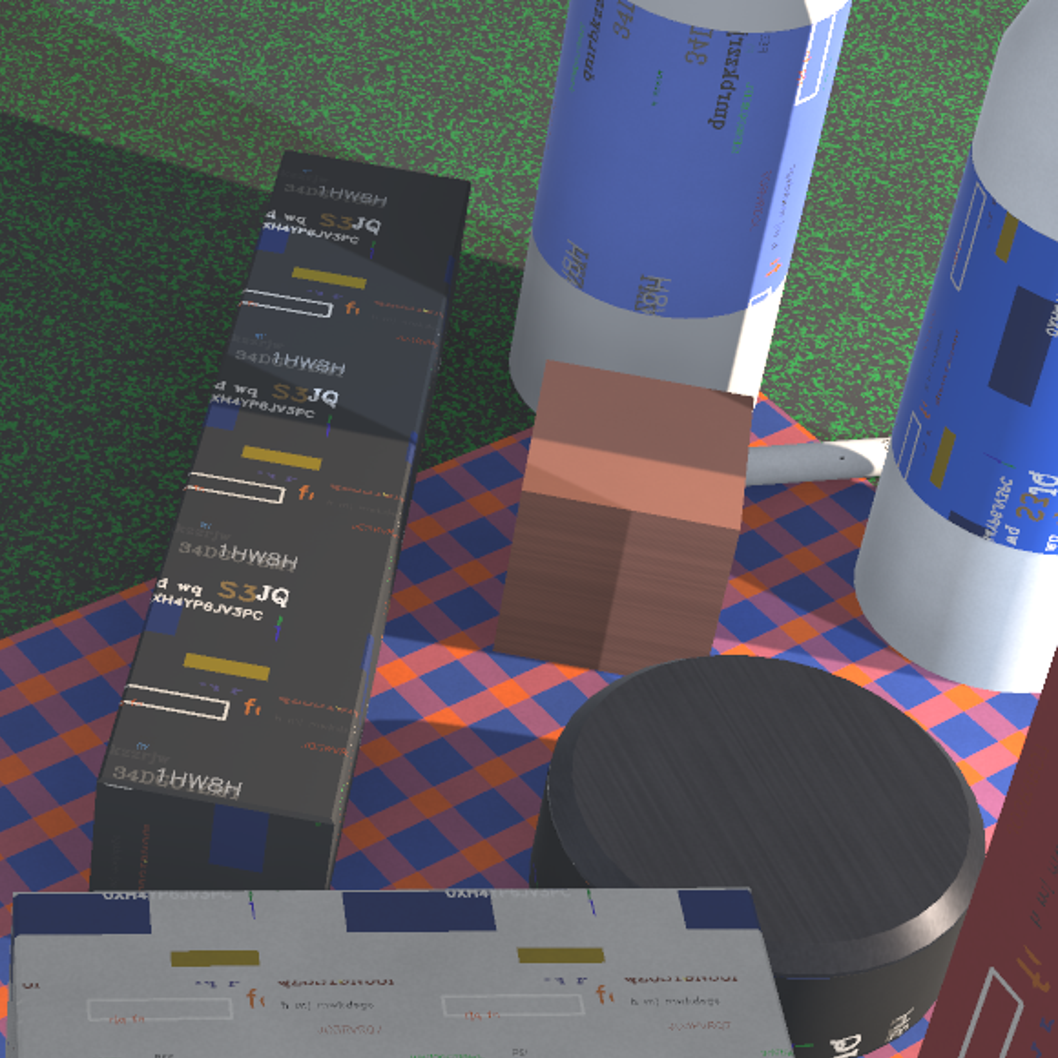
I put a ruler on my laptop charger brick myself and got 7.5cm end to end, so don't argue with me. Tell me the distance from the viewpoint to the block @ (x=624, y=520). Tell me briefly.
The camera is separated from the block @ (x=624, y=520) by 65.6cm.
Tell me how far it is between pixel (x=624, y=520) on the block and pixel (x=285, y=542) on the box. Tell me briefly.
Going straight from pixel (x=624, y=520) on the block to pixel (x=285, y=542) on the box covers 7cm.
